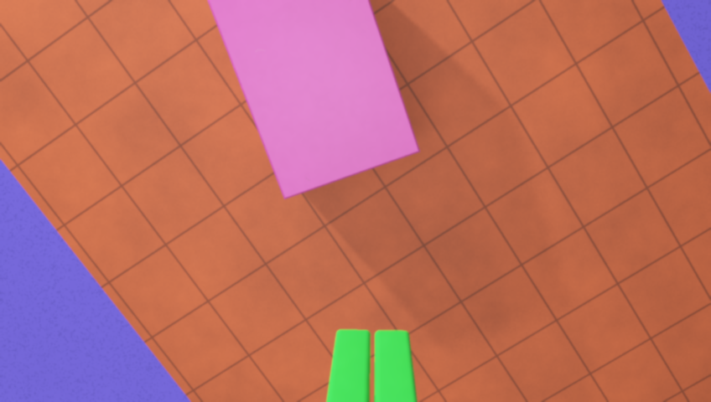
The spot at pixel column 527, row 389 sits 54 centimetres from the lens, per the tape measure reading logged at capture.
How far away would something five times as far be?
That would be 270 centimetres.
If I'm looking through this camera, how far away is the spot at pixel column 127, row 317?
The camera is 52.4 centimetres from the spot at pixel column 127, row 317.
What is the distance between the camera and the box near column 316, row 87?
It's 41.7 centimetres away.
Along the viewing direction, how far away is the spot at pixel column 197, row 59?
The camera is 48.1 centimetres from the spot at pixel column 197, row 59.
